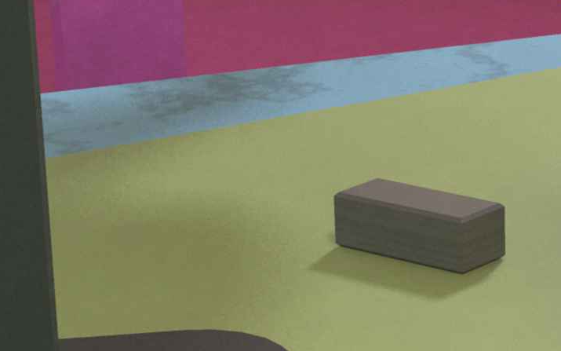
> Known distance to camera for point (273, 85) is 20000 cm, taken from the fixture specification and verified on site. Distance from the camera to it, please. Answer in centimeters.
I think there's been a mix-up: it looks like 86.8 cm, not 20000 cm.
